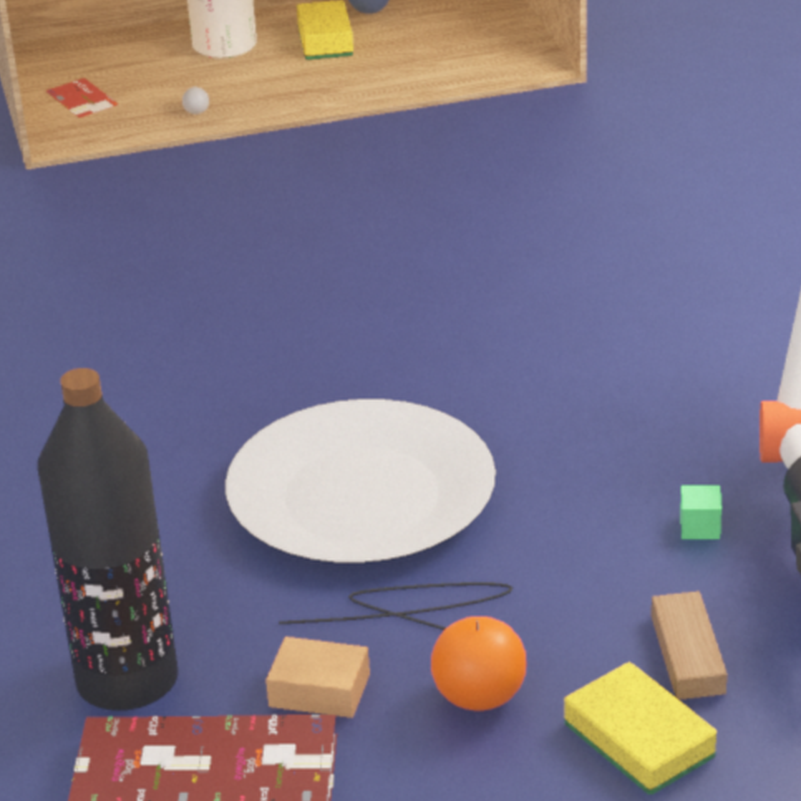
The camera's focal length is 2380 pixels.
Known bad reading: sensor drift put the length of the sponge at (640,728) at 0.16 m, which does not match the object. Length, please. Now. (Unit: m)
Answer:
0.12
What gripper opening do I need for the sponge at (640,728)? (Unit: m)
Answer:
0.08
